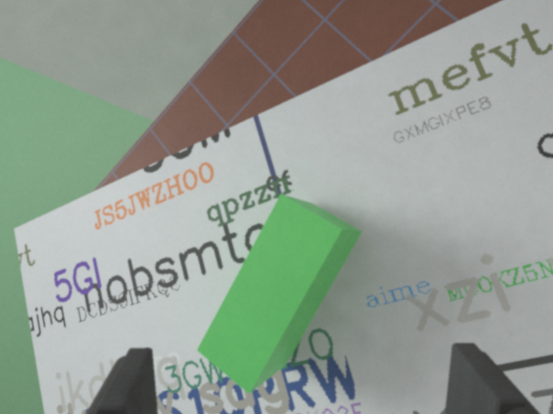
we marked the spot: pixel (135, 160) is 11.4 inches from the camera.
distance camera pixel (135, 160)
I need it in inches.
11.4

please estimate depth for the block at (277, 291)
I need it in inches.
7.5

